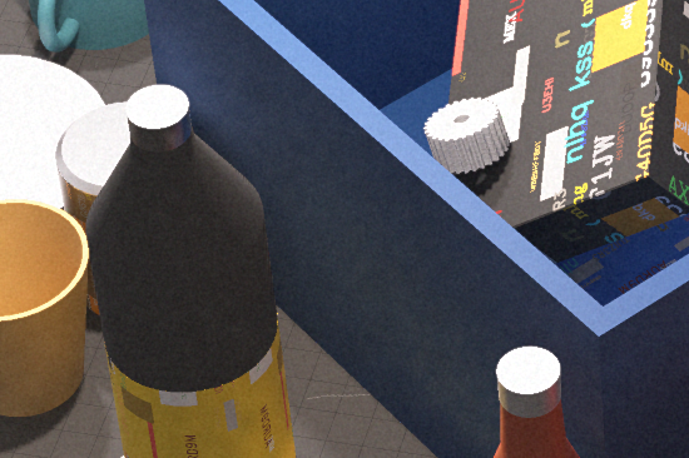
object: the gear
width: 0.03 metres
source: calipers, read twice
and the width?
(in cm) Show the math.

Physical size ≈ 3.0 cm (as stated)
There's nothing to calculate: the width is 3.0 cm.
